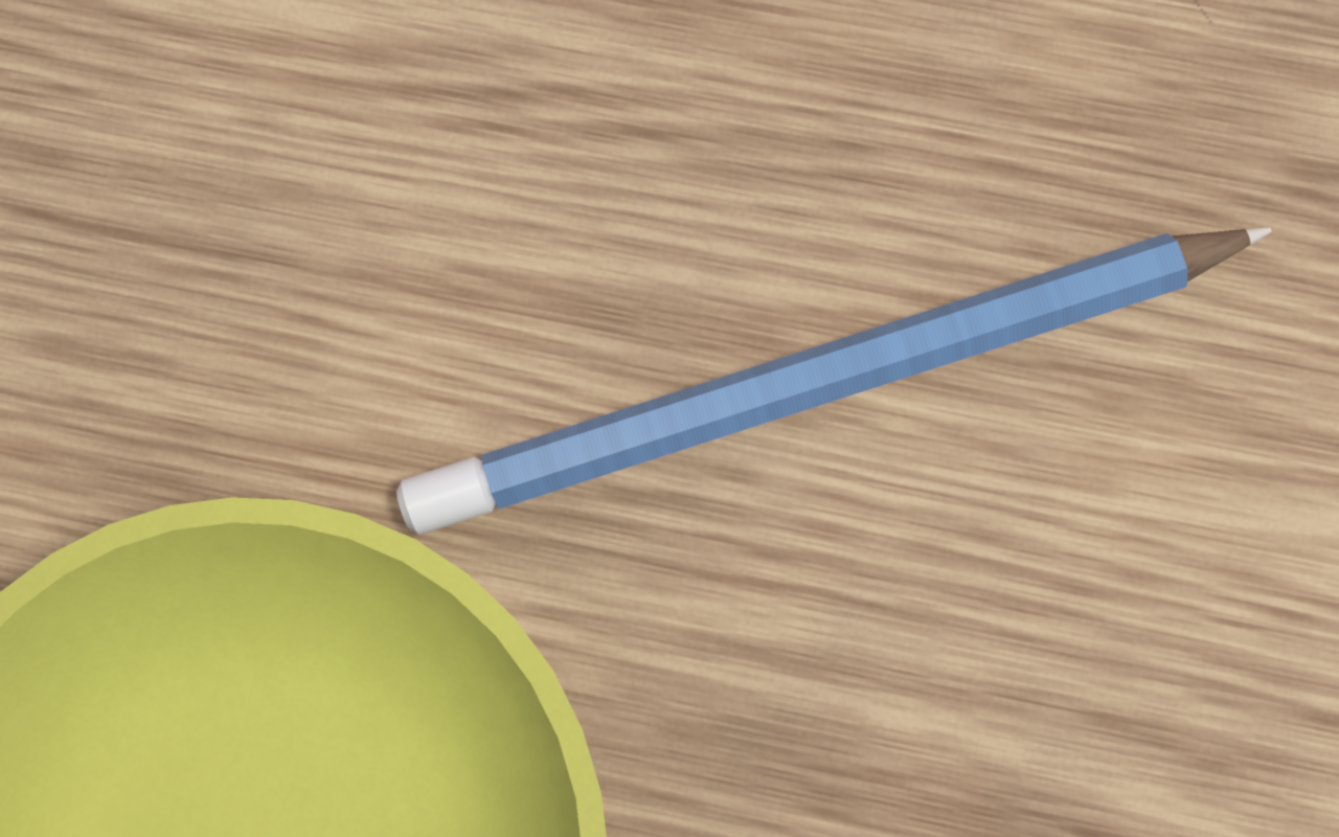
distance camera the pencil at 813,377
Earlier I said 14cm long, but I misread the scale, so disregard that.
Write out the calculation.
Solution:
True size ≈ 11.7 cm
Opposite edges: (401, 510), (1270, 229)
Apparent size = √((1270 − 401)² + (510 − 229)²) = 913 px
Focal length ≈ 2010 px
Distance = focal length × true size / apparent size = 2010 × 11.7 / 913 = 25.8 cm
